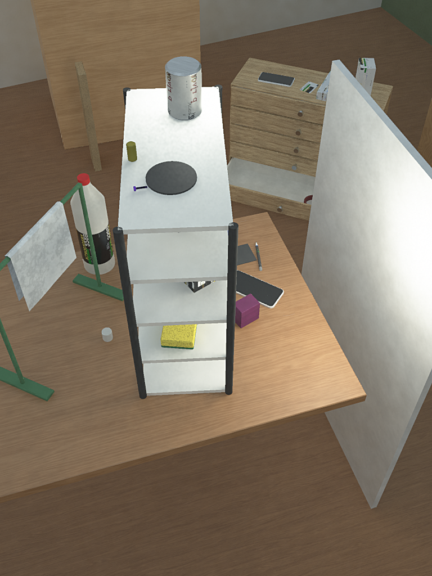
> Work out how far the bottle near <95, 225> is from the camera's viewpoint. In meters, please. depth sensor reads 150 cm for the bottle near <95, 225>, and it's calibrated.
1.5 m
